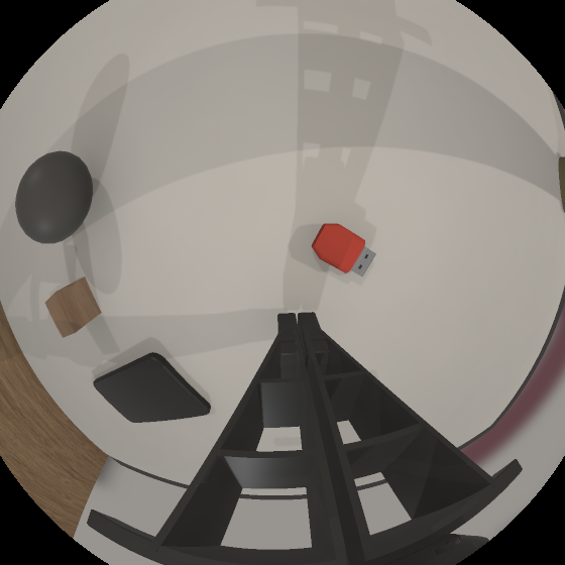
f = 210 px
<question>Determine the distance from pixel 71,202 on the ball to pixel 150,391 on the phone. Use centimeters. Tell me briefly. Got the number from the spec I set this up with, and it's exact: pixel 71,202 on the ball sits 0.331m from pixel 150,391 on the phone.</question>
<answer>Going straight from pixel 71,202 on the ball to pixel 150,391 on the phone covers 33.1 centimeters.</answer>
